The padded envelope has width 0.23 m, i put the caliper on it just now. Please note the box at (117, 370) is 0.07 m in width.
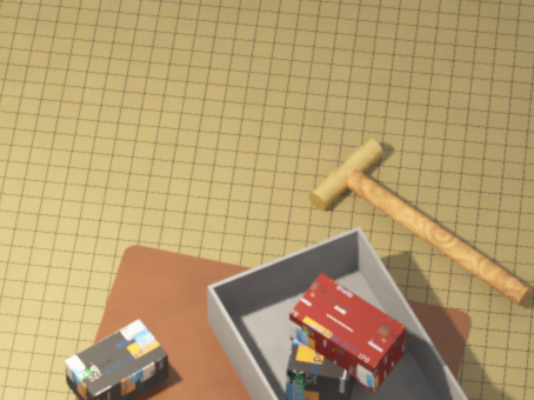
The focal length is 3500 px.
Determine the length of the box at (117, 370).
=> About 0.11 m.
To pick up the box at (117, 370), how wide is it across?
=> 0.07 m.
